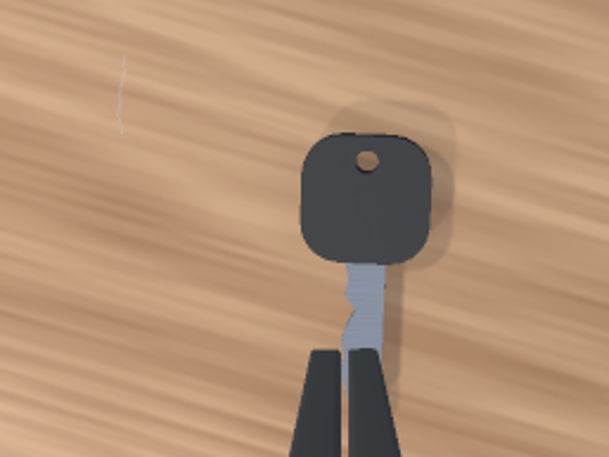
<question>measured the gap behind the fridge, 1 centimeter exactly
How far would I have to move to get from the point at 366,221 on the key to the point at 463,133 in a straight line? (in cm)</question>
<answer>2.2 centimeters</answer>
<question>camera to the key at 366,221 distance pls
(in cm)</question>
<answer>16.4 centimeters</answer>
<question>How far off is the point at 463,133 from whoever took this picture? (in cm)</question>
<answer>16.1 centimeters</answer>
